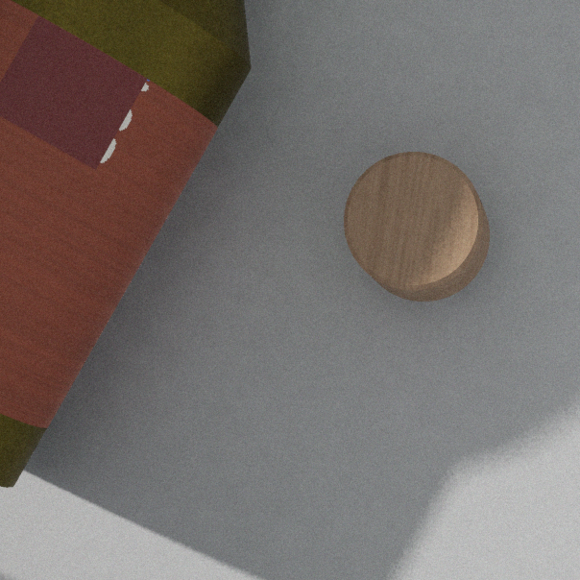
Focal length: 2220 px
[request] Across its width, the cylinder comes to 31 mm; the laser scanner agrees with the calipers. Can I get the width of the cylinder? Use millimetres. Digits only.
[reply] 31
